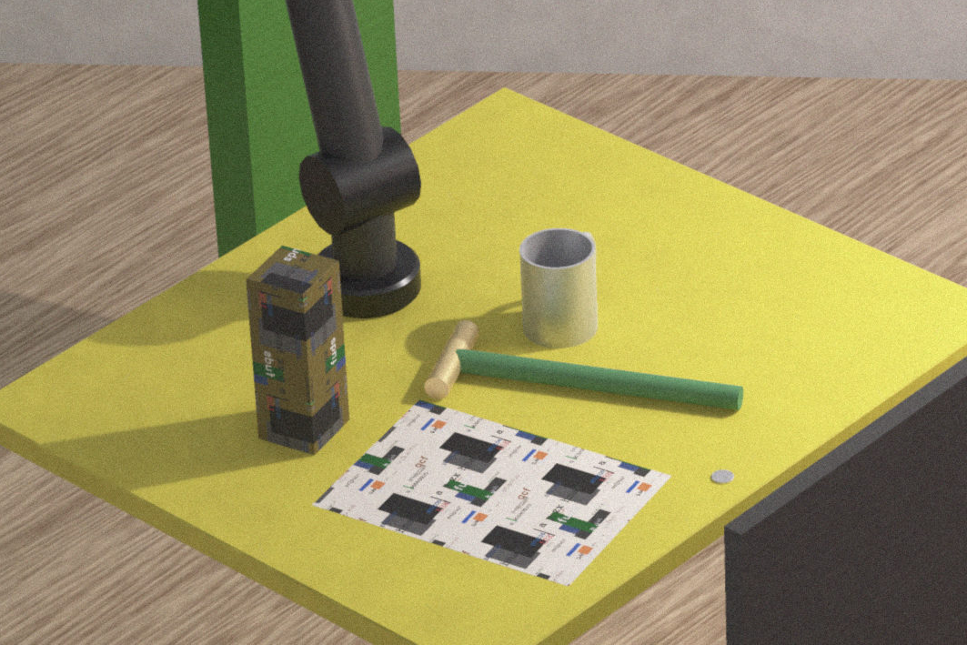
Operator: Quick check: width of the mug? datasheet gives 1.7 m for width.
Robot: It looks closer to 0.08 m, so I'd double-check that 1.7 m.
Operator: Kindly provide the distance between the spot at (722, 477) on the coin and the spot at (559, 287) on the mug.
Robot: 0.3 m
